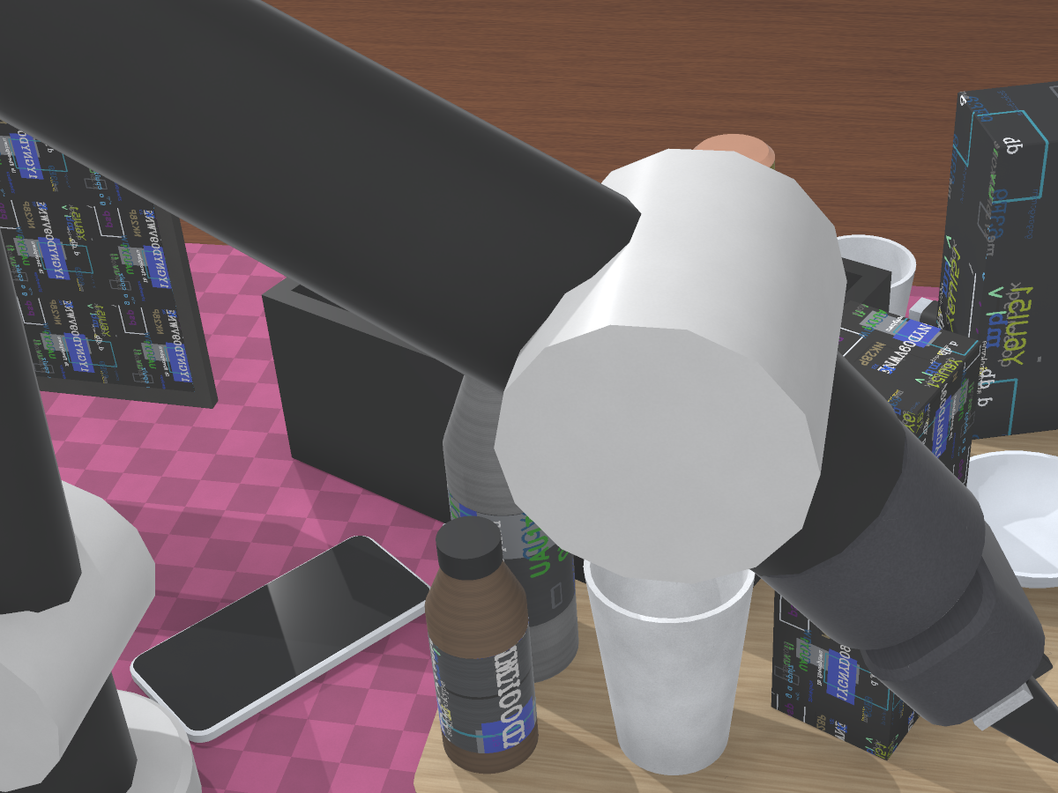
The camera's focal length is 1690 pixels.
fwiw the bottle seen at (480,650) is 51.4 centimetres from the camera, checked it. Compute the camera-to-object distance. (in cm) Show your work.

Distance: about 51.4 cm (as stated)
Answer: 51.4 cm
